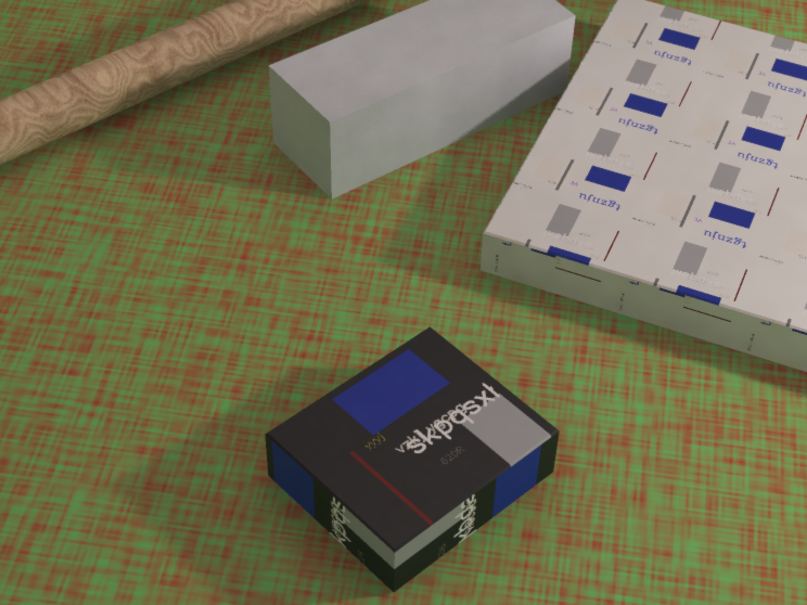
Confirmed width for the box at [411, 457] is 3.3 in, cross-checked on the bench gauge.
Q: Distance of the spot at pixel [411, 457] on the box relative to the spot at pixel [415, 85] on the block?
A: 7.5 in
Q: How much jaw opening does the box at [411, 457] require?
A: 3.3 in
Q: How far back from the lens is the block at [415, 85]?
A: 25.7 in
